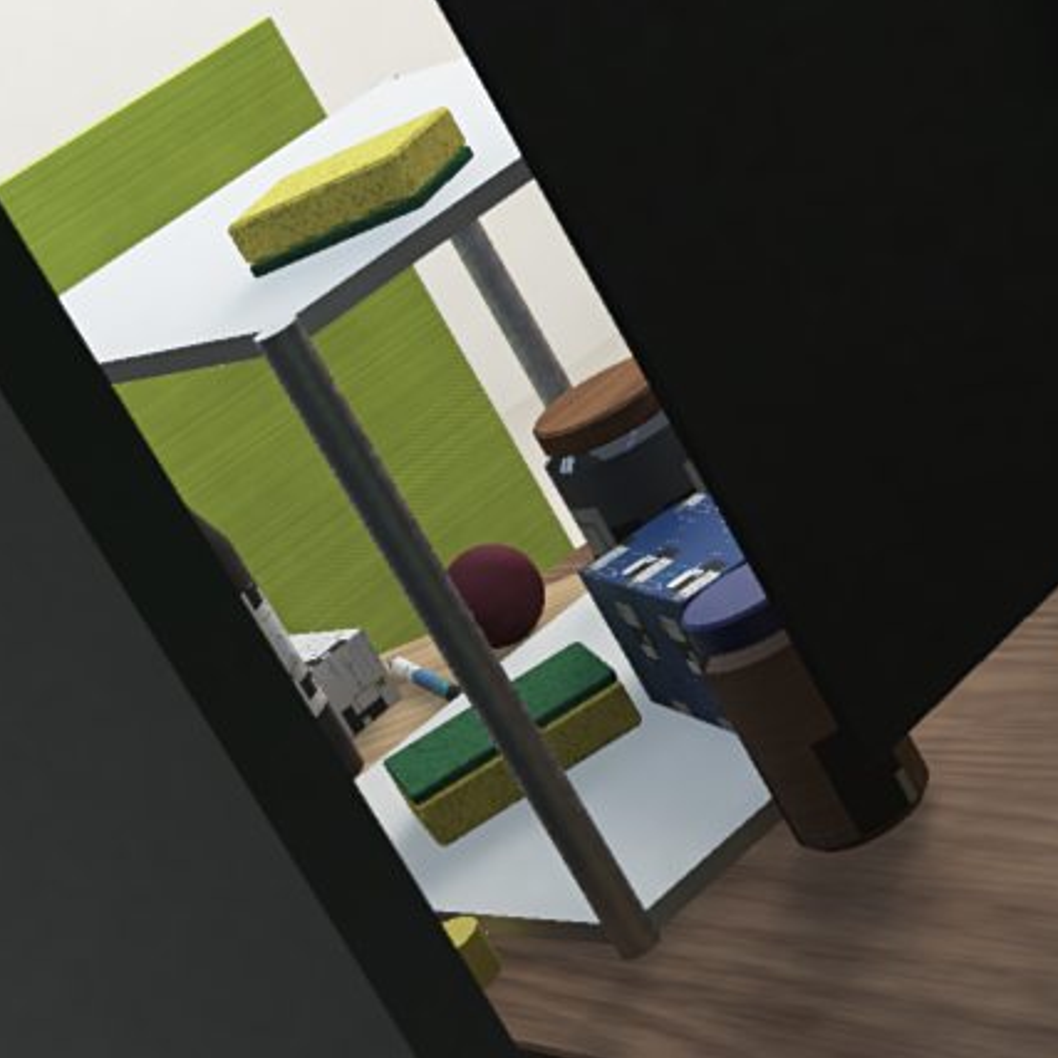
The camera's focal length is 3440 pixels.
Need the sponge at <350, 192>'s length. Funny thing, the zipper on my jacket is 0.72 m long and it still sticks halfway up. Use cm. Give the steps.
Distance from the camera ~ 142.6 cm
Edge pixels: (236, 244), (464, 142)
Apparent size = sqrt((464 - 236)**2 + (244 - 142)**2) = 250 px
Real size = distance from the camera * apparent size / focal length = 142.6 * 250 / 3440 = 10.4 cm
